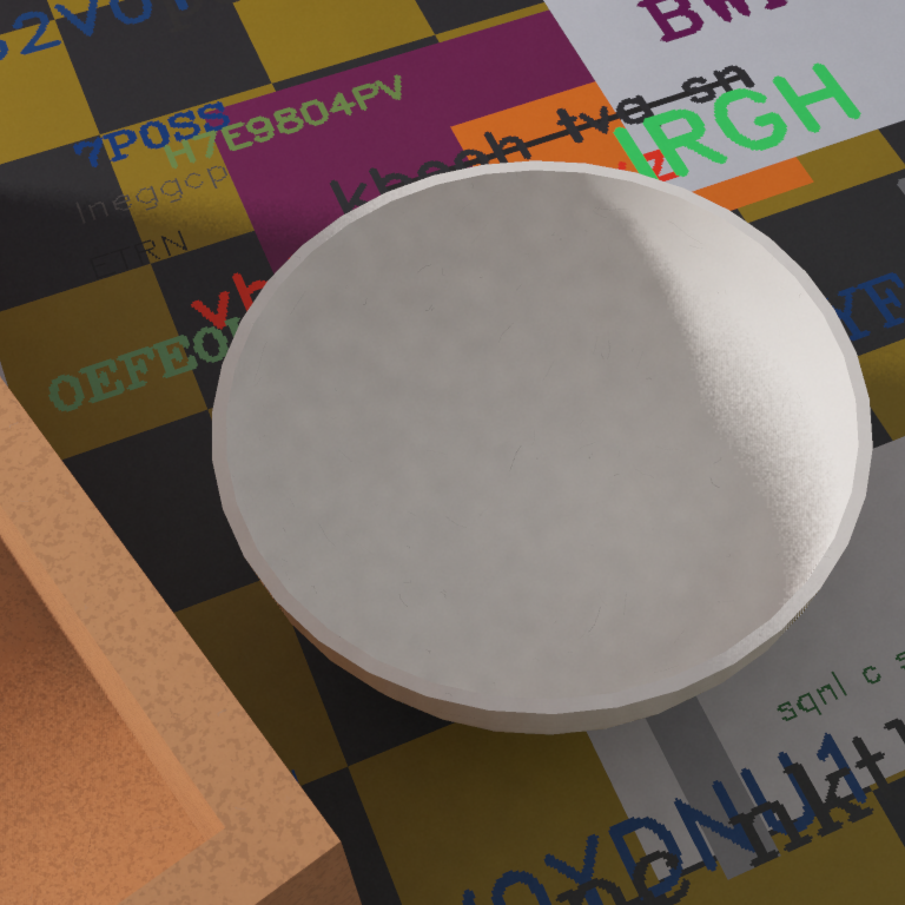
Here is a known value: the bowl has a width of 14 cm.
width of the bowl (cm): 14
